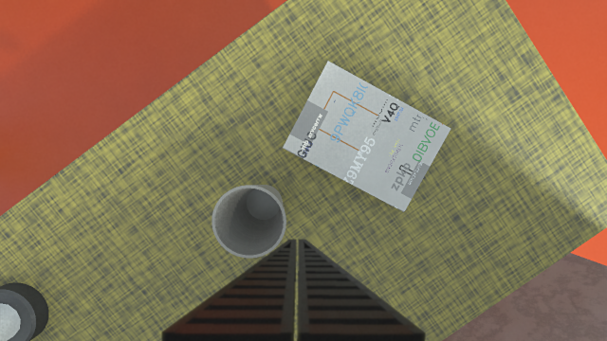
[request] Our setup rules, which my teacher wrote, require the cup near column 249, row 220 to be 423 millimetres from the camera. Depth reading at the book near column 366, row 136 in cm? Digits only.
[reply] 31.7
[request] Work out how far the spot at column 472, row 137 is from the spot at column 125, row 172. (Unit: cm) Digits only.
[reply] 49.9
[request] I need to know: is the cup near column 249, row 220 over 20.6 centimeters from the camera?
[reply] Yes
